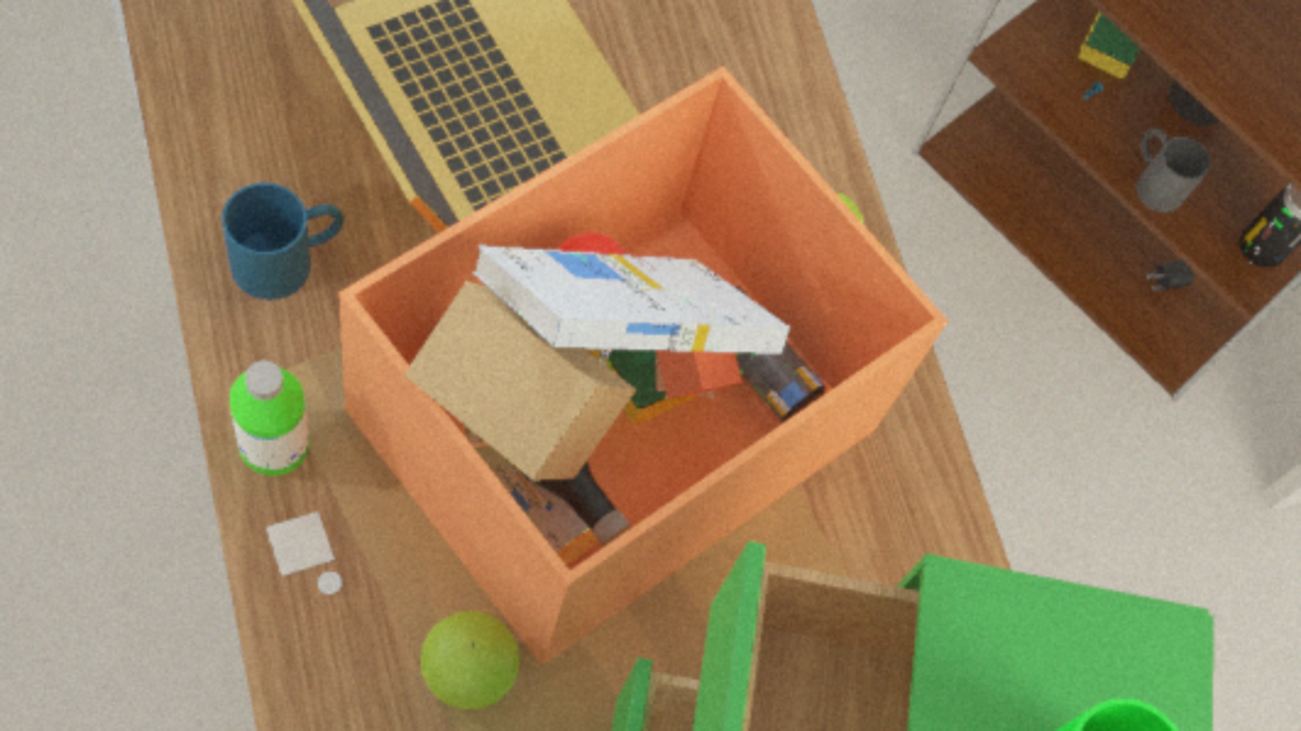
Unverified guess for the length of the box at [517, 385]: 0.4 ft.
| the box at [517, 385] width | 0.3 ft |
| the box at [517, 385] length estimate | 0.5 ft |
